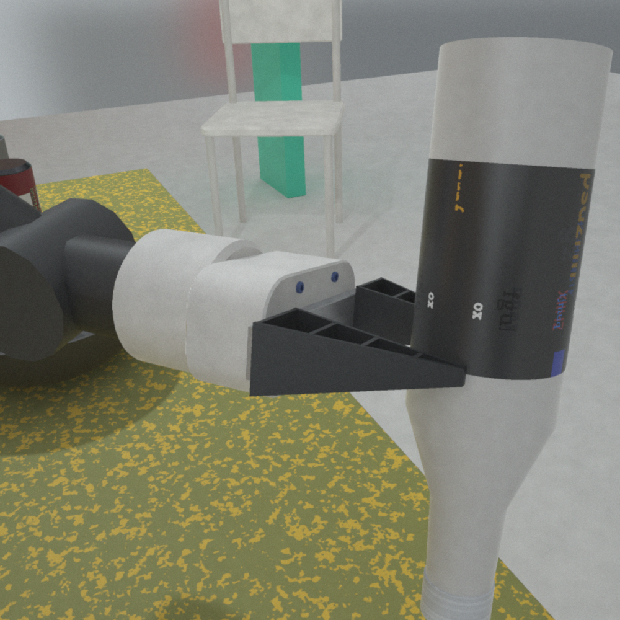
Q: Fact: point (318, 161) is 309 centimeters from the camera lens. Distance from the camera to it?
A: 309 centimeters from the camera.
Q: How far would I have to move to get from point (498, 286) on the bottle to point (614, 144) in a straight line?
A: It comes to 331.4 centimeters.
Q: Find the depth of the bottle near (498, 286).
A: The camera is 21.5 centimeters from the bottle near (498, 286).
